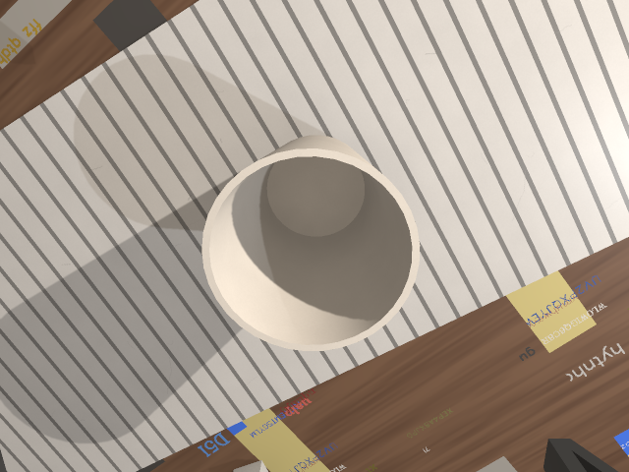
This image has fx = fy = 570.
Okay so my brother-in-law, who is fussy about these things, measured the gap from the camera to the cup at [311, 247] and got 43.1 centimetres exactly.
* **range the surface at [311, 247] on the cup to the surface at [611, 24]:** 26.1 centimetres
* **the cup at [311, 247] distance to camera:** 43.1 centimetres
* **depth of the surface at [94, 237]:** 45.7 centimetres
